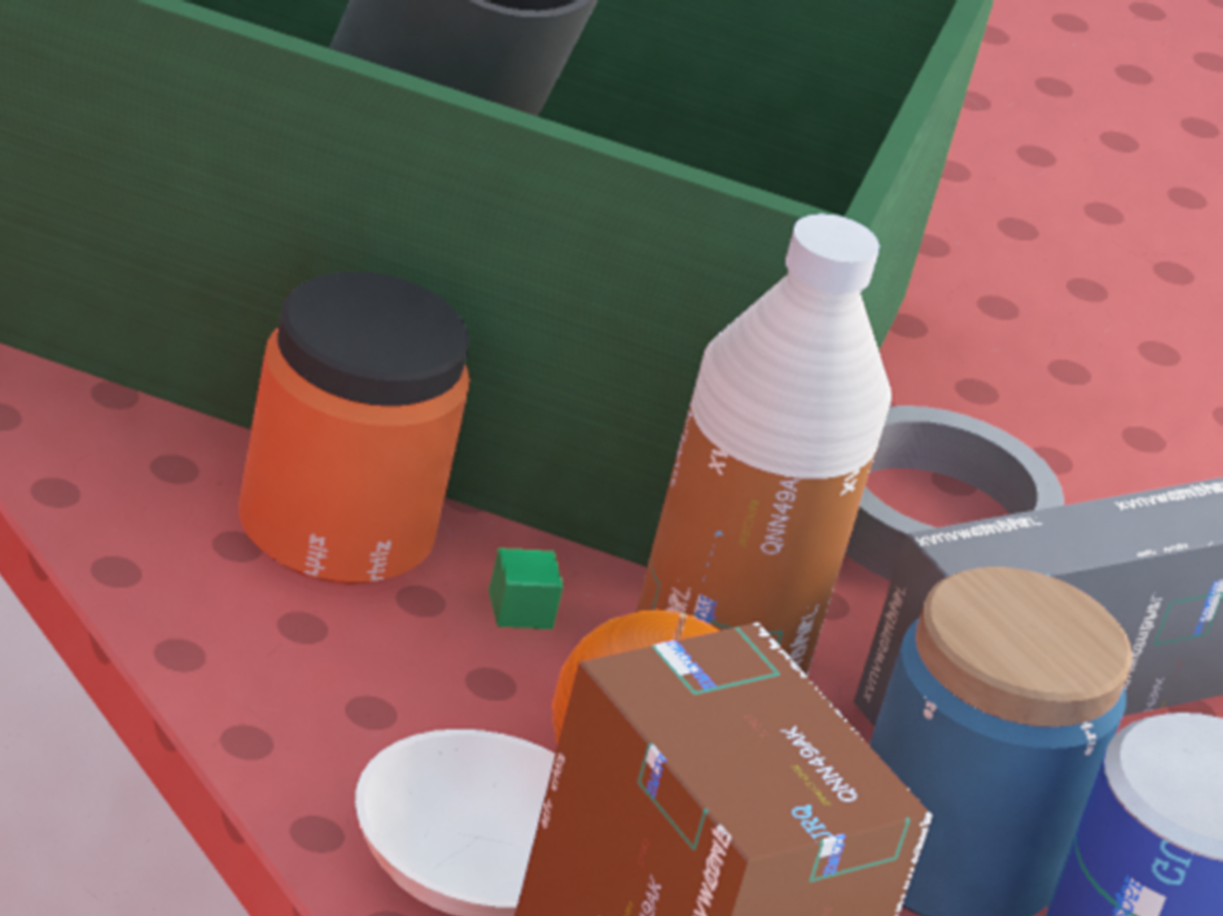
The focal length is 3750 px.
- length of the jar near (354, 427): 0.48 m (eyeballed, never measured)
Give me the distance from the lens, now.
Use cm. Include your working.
Actual size ≈ 11.7 cm
Endpoints: (324, 581), (385, 275)
Size in pixels = sqrt((385 - 324)^2 + (581 - 275)^2) = 312 px
Distance from the camera = focal length * actual size / size in pixels = 3750 * 11.7 / 312 = 140.6 cm
